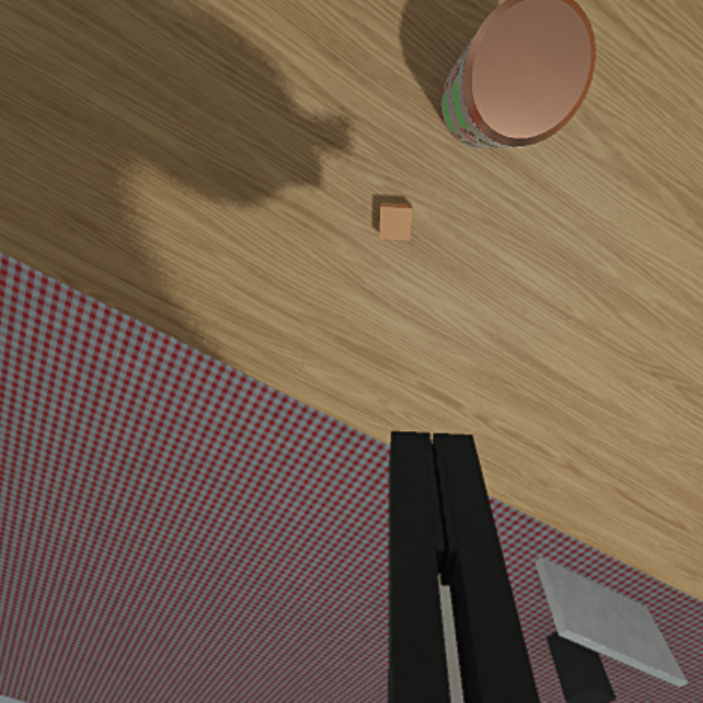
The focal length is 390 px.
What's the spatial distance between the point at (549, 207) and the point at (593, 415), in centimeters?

Approximately 23.6 cm.

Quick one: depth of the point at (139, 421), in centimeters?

Approximately 165 cm.

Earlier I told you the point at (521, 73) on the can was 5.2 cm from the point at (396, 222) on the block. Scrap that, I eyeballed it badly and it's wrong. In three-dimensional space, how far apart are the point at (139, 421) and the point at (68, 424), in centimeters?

Approximately 31.5 cm.

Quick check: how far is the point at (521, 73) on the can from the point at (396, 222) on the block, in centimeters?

Approximately 14.3 cm.

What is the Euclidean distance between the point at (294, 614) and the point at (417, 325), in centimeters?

Approximately 237.5 cm.

